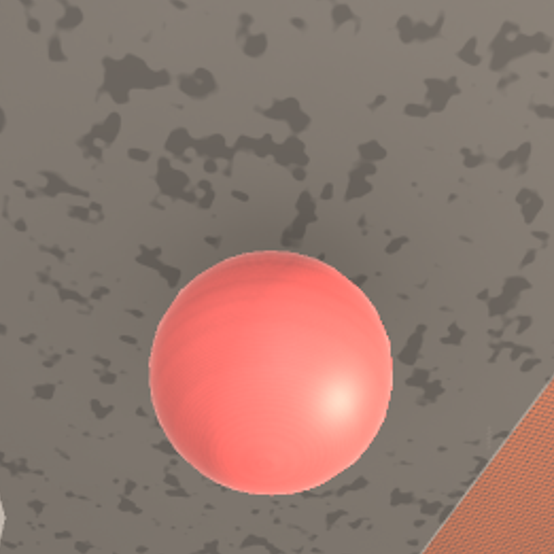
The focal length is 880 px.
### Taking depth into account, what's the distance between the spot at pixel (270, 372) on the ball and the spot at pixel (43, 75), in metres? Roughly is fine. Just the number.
0.06

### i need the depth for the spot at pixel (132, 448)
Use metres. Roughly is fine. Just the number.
0.21

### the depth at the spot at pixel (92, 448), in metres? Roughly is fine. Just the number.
0.21

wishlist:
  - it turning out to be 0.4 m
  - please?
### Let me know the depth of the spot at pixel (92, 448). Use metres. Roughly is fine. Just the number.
0.21

